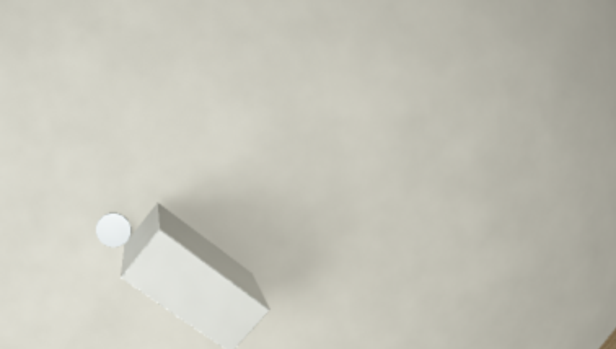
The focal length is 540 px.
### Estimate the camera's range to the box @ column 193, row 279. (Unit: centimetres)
31.7 cm

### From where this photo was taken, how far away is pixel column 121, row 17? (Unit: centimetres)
33.7 cm

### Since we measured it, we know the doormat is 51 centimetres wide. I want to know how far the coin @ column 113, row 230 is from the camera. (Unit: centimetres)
36 cm

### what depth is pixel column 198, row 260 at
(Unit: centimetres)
31.6 cm

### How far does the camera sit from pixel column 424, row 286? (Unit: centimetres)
44.5 cm

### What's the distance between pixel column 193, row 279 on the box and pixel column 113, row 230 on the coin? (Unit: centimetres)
8.3 cm

